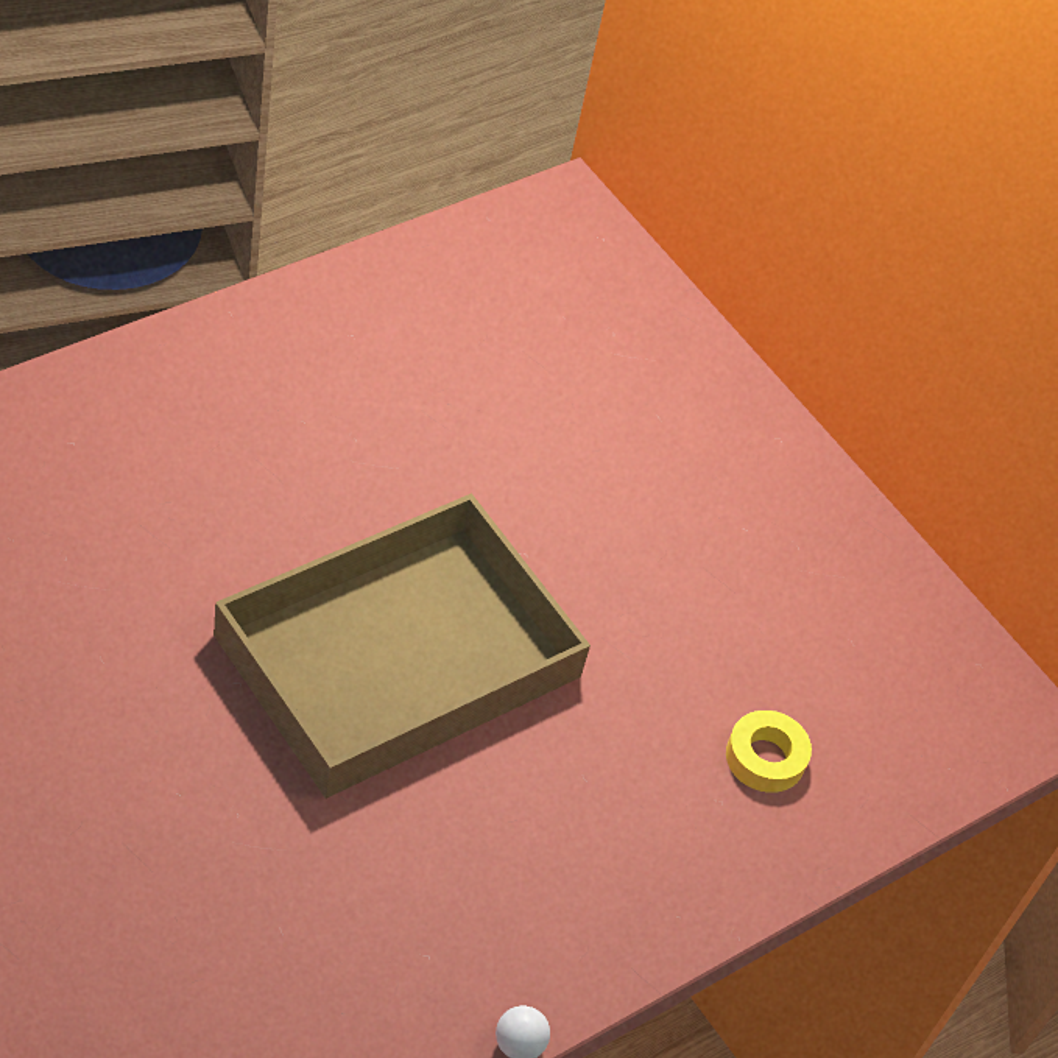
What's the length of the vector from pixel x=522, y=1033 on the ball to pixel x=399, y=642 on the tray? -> 0.35 m.
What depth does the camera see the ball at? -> 1.49 m.
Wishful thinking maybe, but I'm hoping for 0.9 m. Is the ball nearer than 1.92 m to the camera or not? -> Yes.
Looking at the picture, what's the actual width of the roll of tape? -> 0.06 m.
